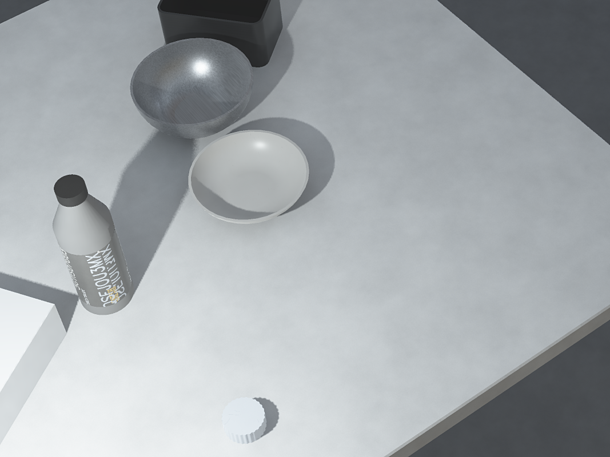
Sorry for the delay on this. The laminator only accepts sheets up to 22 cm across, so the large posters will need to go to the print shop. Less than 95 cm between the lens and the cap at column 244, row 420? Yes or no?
no
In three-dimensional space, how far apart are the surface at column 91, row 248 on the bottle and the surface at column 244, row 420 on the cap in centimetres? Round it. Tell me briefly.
Close to 23 cm.
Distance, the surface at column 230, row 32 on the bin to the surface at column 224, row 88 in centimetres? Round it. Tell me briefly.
About 7 cm, straight-line.
